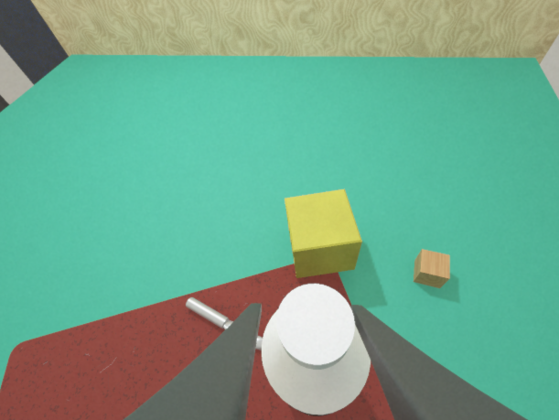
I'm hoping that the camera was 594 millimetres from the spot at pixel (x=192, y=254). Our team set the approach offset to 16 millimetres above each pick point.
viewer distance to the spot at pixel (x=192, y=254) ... 336 millimetres.
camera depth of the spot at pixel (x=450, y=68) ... 505 millimetres.
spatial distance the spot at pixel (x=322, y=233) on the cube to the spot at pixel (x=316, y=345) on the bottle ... 160 millimetres.
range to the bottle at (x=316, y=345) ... 107 millimetres.
